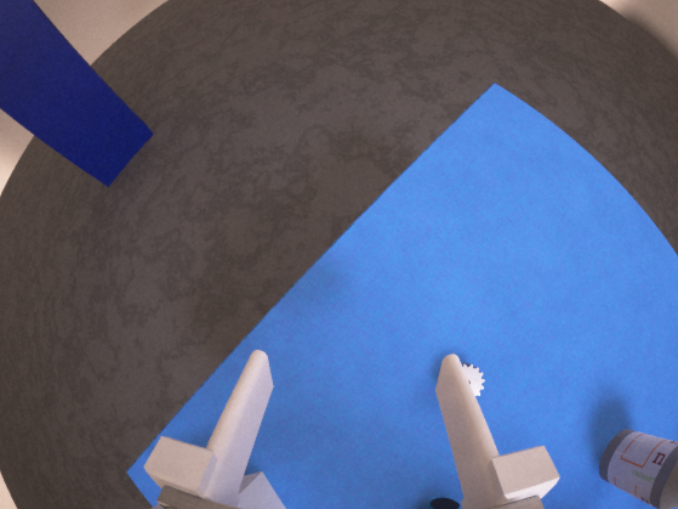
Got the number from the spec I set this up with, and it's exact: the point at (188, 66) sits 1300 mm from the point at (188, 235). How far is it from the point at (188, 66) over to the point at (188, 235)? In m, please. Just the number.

1.3

